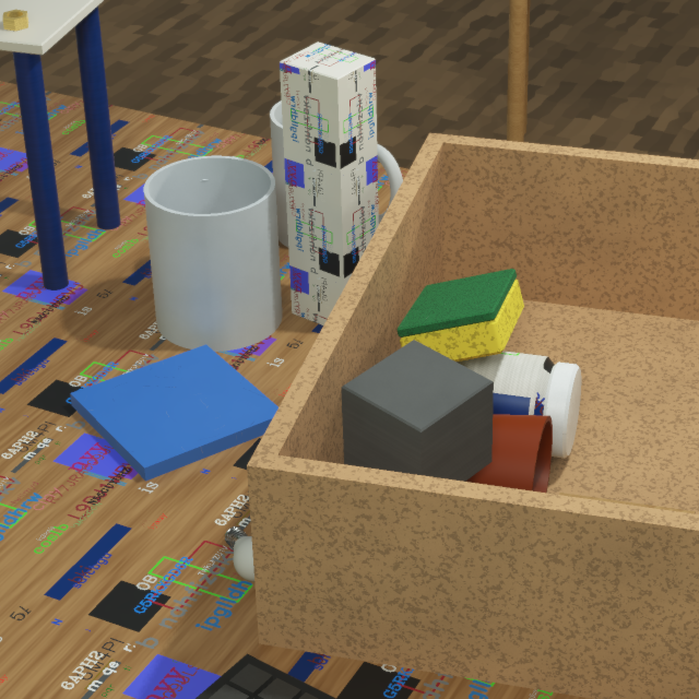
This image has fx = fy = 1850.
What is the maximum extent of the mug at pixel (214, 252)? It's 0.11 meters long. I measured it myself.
0.11 meters

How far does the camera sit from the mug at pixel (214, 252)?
0.979 meters

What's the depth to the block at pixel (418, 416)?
0.788 meters

